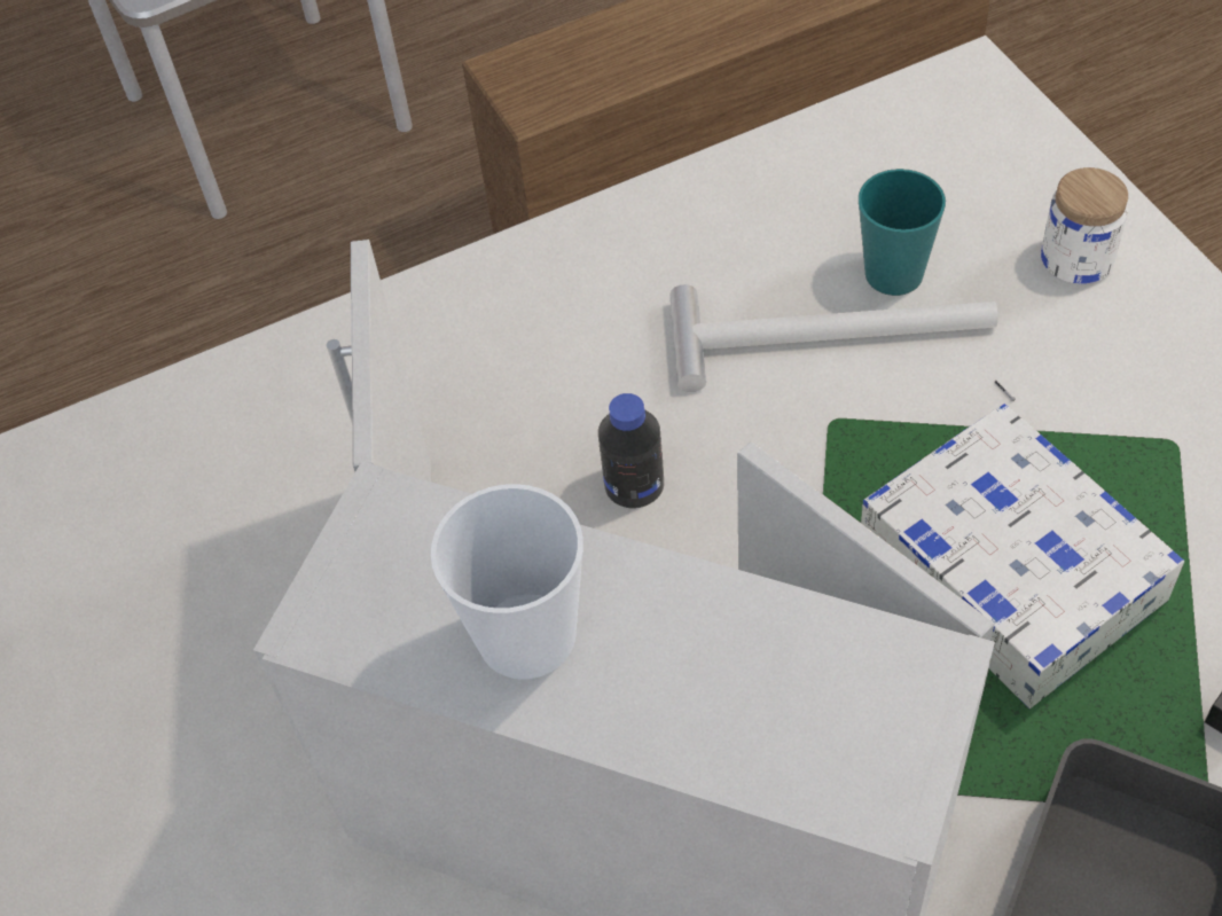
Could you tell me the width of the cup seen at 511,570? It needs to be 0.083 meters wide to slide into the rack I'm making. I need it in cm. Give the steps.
Depth ≈ 96.2 cm
Edge pixels: (457, 614), (583, 541)
Span in the image = √((583 - 457)² + (614 - 541)²) = 146 px
Focal length ≈ 1650 px
Actual span = depth · span in the image / focal length = 96.2 · 146 / 1650 = 8.5 cm
